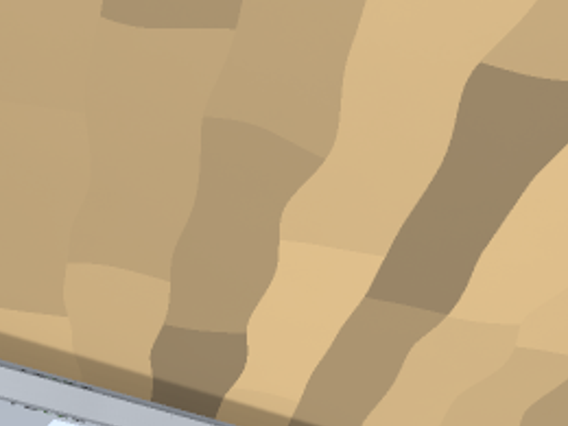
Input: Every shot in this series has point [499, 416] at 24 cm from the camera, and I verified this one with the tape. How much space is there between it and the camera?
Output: That's given as 24 cm.
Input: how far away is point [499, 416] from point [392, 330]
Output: 6.2 cm
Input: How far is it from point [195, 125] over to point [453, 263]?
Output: 7 cm
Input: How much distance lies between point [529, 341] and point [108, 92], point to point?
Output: 12.8 cm
